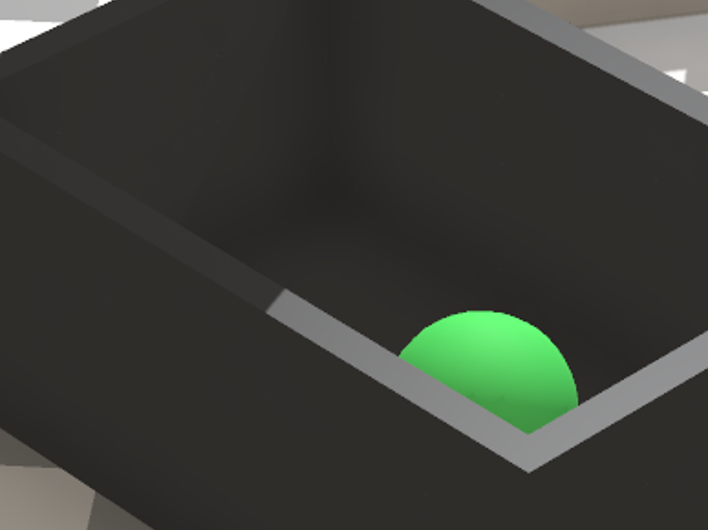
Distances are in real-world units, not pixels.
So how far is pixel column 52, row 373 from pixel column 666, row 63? 0.35 m
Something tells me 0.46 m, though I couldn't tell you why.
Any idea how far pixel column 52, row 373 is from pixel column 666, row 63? 0.35 m
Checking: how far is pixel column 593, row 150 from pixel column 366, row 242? 0.13 m
